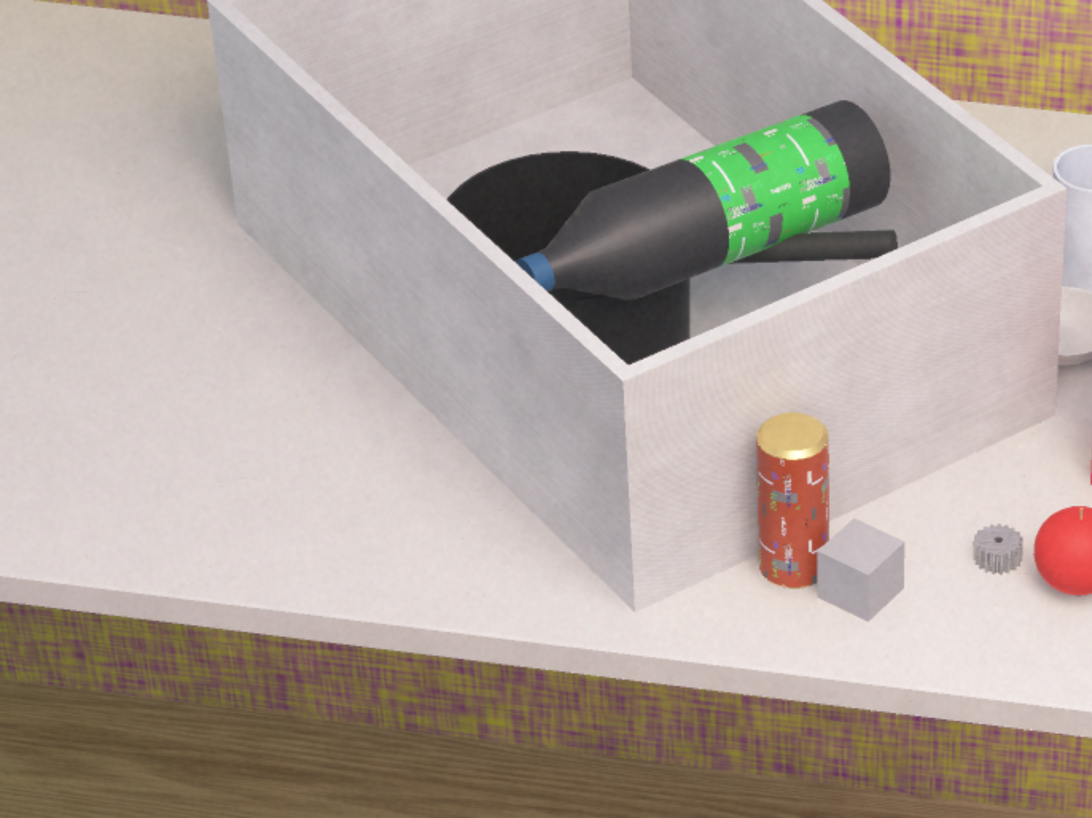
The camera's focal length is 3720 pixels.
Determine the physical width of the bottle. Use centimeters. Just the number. 9
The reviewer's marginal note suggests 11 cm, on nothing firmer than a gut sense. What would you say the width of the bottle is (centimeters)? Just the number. 9
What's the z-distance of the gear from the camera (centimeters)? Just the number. 281
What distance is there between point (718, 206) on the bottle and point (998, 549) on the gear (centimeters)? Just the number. 34
